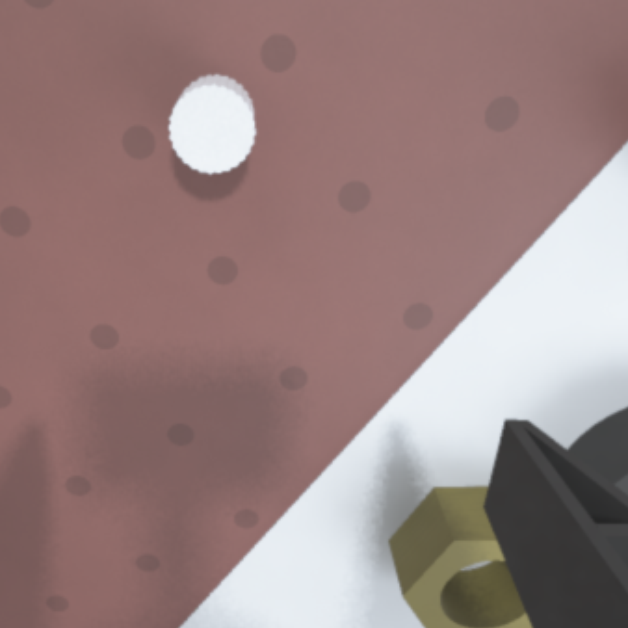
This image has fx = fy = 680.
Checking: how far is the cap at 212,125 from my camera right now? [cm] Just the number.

12.6

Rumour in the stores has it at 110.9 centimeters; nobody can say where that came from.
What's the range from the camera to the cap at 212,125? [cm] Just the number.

12.6

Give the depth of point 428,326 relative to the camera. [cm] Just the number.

16.6

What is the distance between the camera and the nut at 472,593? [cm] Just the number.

19.4

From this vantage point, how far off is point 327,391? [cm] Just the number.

17.2

